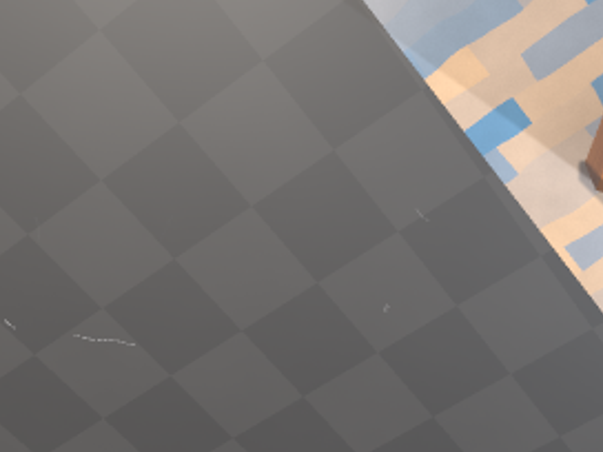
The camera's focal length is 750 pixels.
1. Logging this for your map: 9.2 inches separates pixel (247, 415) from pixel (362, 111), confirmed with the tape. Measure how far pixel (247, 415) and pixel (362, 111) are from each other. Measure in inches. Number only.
9.2
